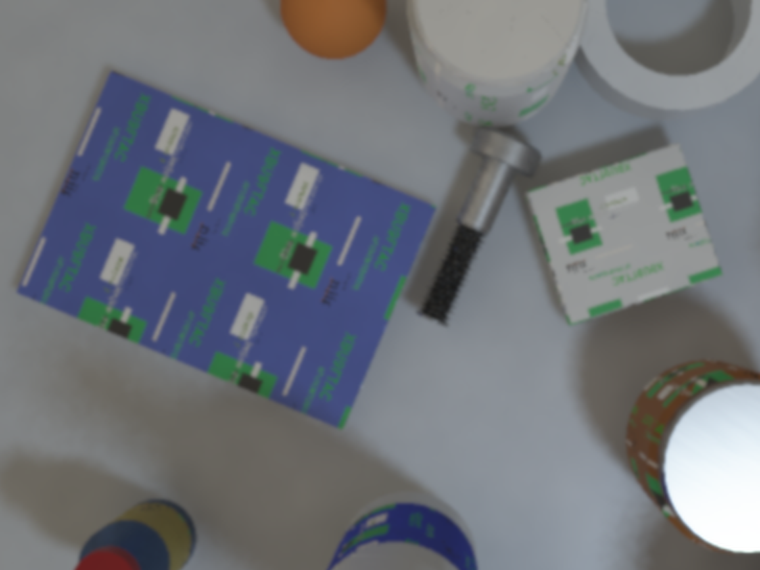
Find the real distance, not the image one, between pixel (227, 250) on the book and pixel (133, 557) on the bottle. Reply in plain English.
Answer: Around 178 millimeters.
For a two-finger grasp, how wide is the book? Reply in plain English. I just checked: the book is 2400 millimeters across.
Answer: I think there's been a mix-up: it looks like 131 millimeters, not 2400 millimeters.
